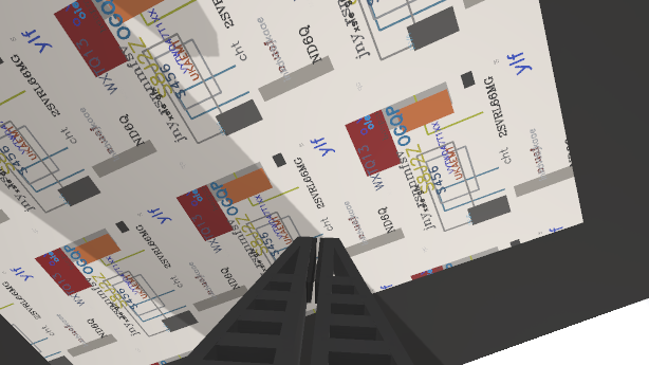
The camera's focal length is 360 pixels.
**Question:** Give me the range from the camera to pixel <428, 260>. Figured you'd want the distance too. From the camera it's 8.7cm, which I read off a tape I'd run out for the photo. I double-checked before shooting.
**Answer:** 8.7cm

